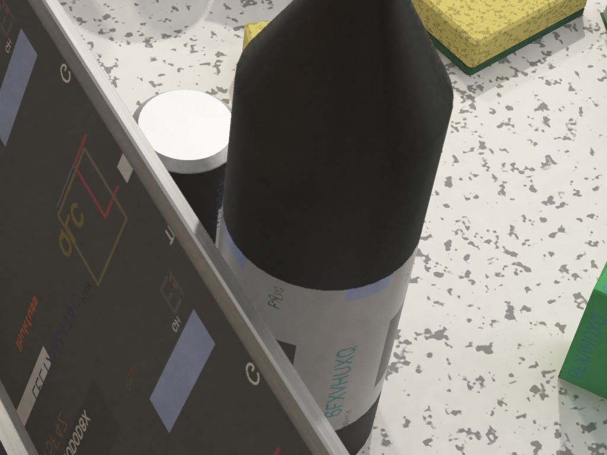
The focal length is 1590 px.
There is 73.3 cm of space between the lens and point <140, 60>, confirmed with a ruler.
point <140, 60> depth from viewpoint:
73.3 cm.
